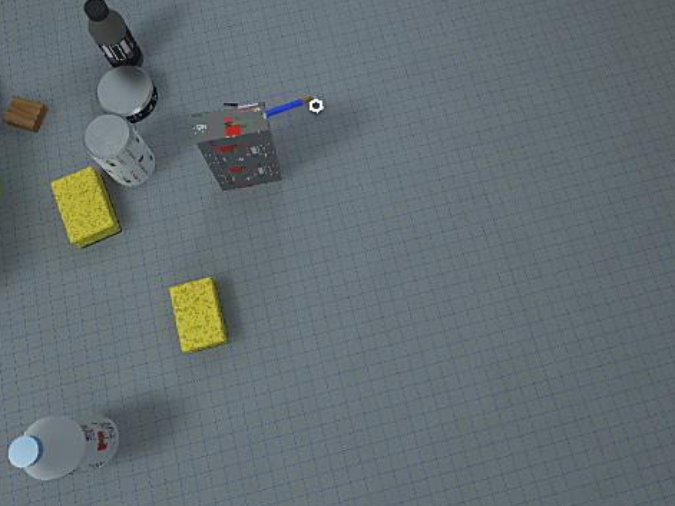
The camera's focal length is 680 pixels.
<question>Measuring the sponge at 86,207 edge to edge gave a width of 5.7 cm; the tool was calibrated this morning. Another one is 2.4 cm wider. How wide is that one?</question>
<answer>8.1 cm.</answer>
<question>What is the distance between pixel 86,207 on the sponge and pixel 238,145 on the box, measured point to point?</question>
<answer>Approximately 22 cm.</answer>
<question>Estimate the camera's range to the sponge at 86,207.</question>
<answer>Approximately 80 cm.</answer>
